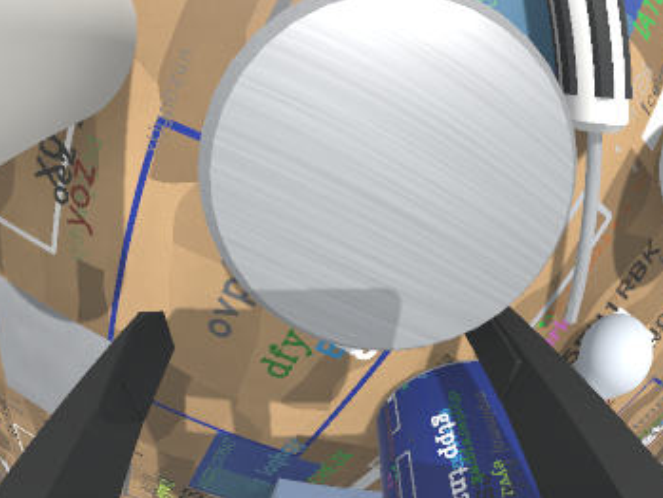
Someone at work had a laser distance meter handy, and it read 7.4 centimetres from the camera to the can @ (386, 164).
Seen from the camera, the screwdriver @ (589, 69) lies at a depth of 7.7 centimetres.
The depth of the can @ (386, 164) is 7.4 centimetres.
